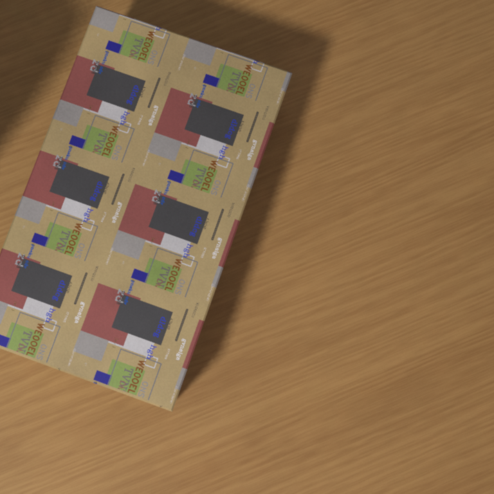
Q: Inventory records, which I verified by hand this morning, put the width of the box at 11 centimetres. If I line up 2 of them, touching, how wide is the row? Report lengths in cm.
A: 22 cm.
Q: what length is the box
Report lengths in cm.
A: 18.6 cm.
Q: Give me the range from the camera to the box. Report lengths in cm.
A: 41 cm.
